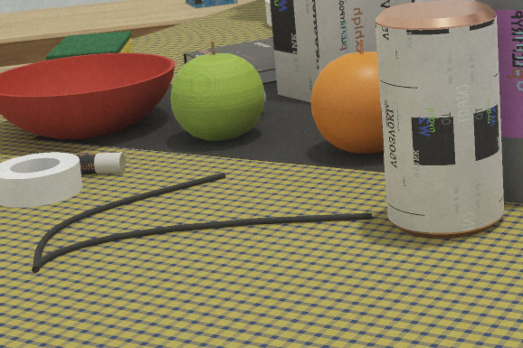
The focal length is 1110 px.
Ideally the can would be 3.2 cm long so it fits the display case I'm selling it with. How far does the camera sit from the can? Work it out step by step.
Actual size ≈ 12.9 cm
Endpoints: (434, 1), (447, 237)
Size in the image = √((447 - 434)² + (237 - 1)²) = 236 px
Depth = focal length × actual size / size in the image = 1110 × 12.9 / 236 = 60.7 cm
